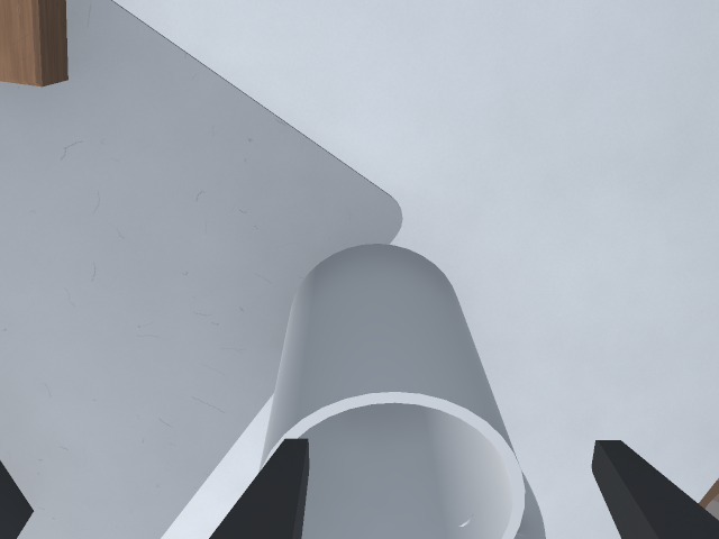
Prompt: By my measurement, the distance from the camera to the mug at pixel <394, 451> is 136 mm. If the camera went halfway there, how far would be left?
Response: 68 mm

